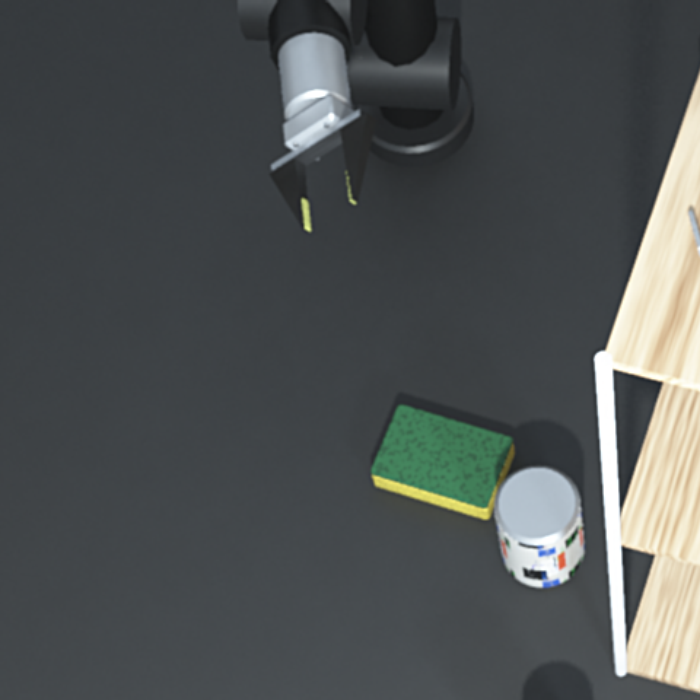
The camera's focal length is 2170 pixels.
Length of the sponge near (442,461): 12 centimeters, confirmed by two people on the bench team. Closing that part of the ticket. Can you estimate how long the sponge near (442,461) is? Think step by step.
Physical size = 12.0 cm (given)
There's nothing to calculate: the length is 12.0 cm.
